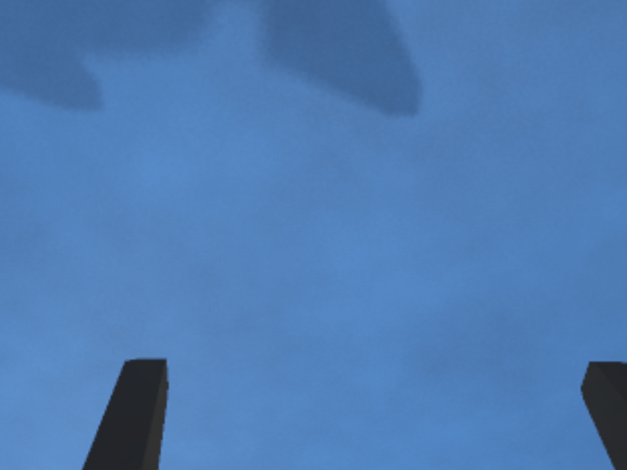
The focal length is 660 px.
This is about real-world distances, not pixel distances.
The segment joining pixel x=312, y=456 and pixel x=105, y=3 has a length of 6.6 inches.
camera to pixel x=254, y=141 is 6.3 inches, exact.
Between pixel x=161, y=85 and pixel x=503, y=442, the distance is 6.4 inches.
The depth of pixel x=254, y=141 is 6.3 inches.
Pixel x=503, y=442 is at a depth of 9 inches.
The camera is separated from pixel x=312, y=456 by 8.9 inches.
